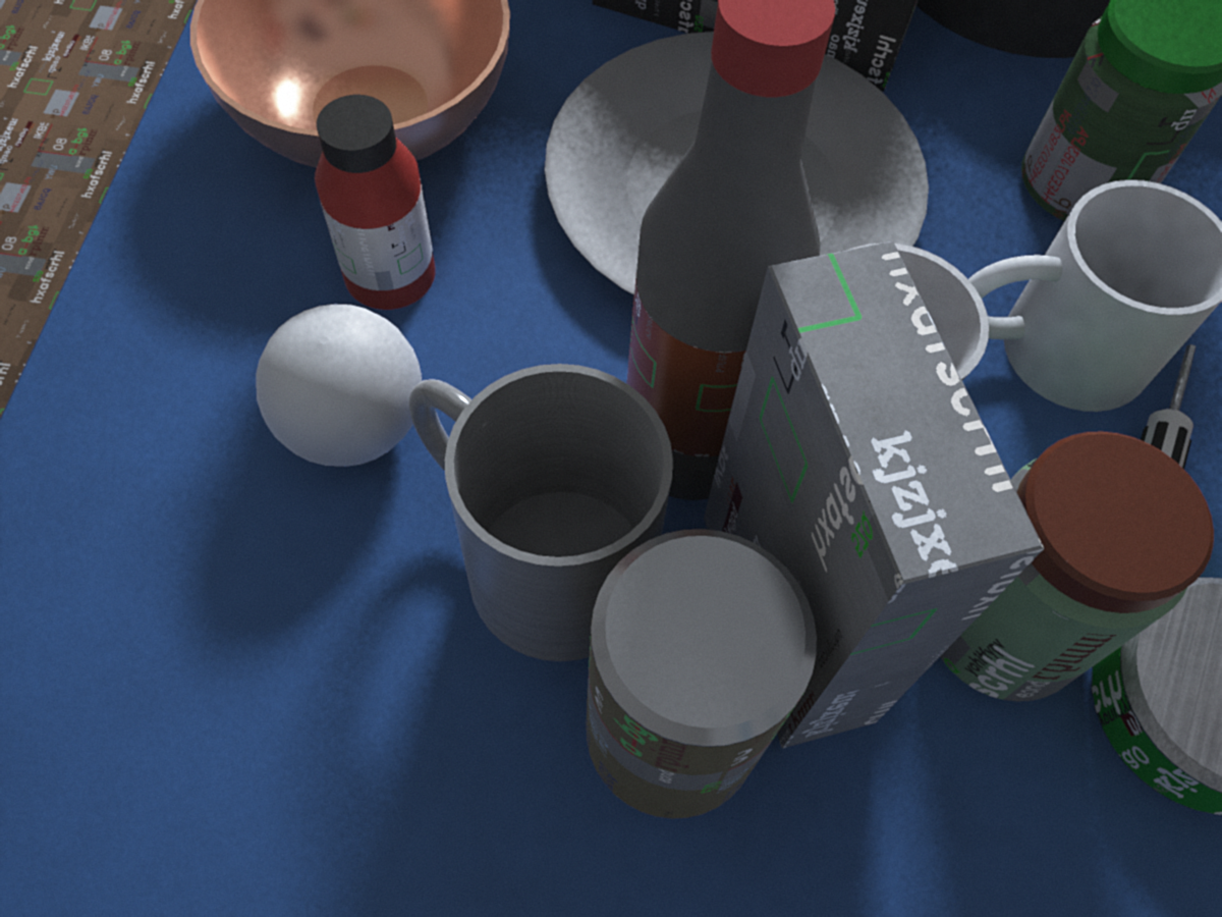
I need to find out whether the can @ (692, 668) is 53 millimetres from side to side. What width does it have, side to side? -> I'd say 62 millimetres.
